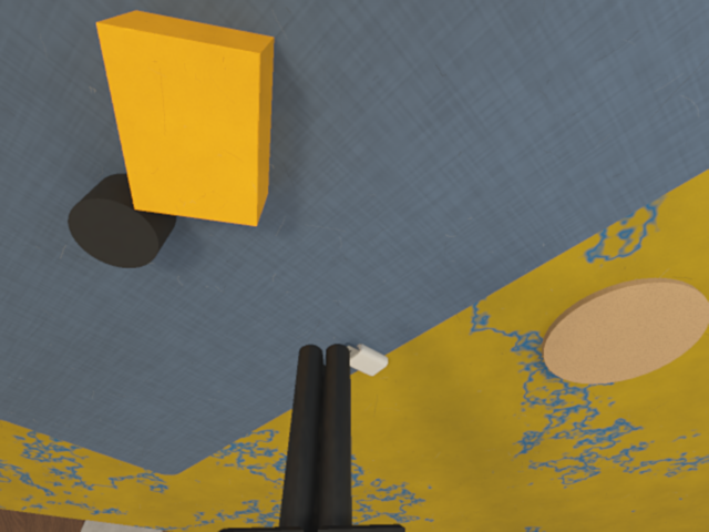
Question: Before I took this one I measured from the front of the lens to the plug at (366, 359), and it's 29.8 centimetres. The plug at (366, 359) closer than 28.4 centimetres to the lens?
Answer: no

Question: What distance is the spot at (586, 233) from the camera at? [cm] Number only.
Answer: 23.6

